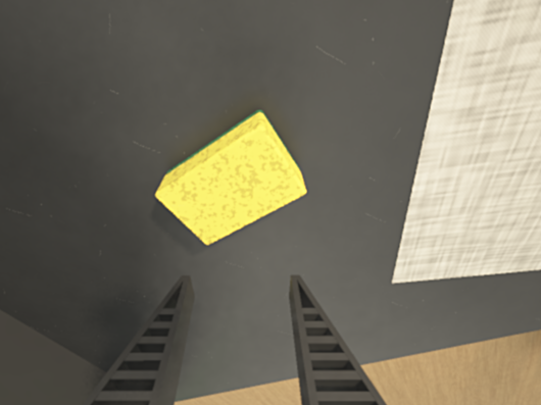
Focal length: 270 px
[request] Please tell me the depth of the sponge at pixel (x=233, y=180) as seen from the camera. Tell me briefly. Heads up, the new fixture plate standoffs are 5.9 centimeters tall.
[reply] Roughly 19.6 centimeters.
